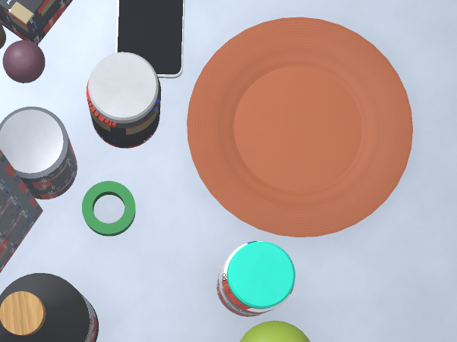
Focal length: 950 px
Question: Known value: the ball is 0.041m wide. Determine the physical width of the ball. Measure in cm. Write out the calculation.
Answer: True span ≈ 4.1 cm (given)
Answer: 4.1 cm
